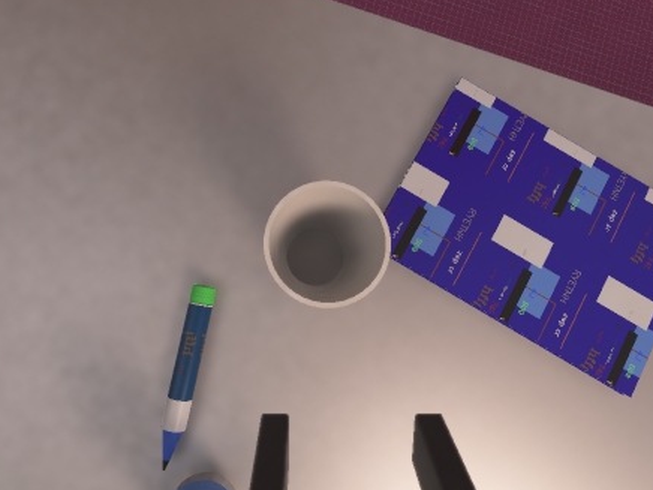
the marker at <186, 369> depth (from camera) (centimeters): 33.8
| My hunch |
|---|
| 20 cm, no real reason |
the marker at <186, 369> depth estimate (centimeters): 33.8
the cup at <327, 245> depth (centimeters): 37.2
